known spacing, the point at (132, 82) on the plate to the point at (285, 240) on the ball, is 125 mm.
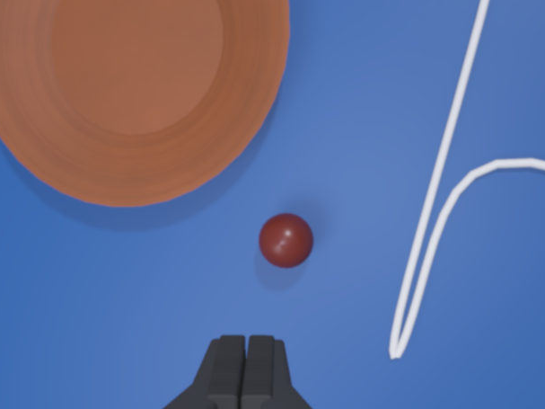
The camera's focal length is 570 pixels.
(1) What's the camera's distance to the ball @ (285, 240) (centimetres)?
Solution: 27.3 cm
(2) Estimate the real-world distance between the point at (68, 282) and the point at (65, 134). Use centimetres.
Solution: 8.7 cm
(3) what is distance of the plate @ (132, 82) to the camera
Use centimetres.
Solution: 31.1 cm
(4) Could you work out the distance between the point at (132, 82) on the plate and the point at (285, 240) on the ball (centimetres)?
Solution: 12.5 cm
